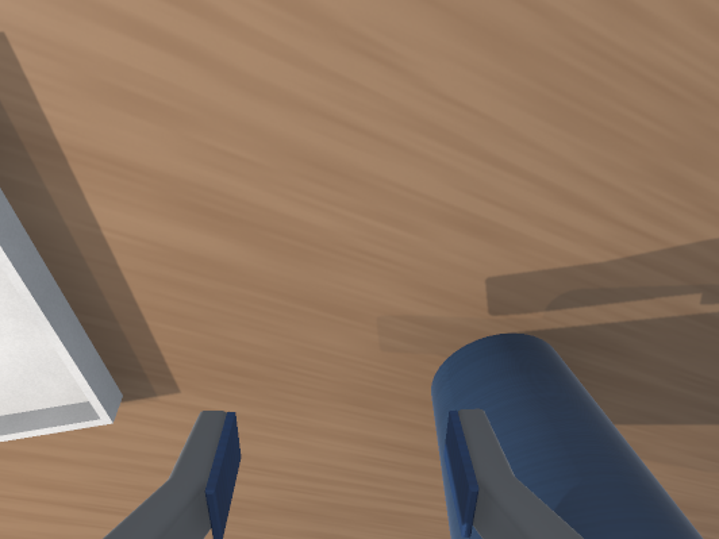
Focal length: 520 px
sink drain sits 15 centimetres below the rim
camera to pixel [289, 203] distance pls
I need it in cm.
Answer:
About 15.2 centimetres.
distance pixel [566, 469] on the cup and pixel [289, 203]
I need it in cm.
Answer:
About 10.6 centimetres.
